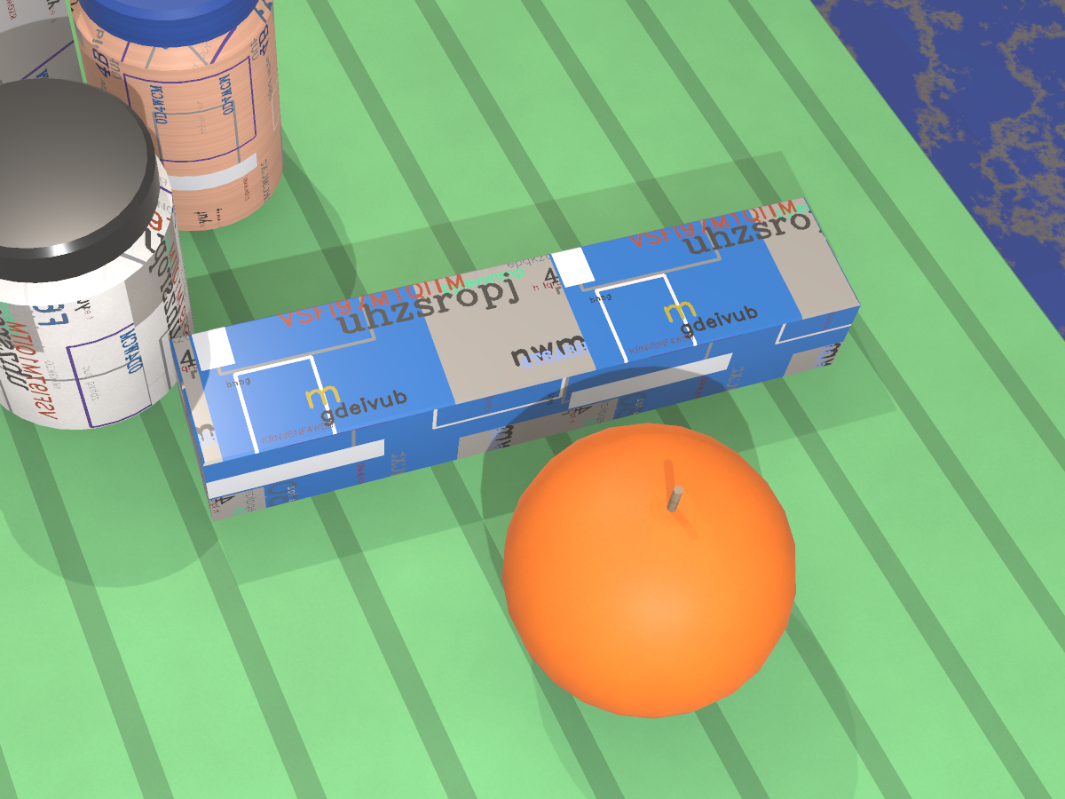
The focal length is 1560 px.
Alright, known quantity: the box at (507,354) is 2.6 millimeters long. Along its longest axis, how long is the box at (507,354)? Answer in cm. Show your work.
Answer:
2.6 millimeters can't be right, so I'll go by the picture.
Depth ≈ 47.7 cm
Edges: (189, 430), (839, 265)
Size in the image = √((839 - 189)² + (430 - 265)²) = 671 px
True size = depth · size in the image / focal length = 47.7 · 671 / 1560 = 20.5 cm
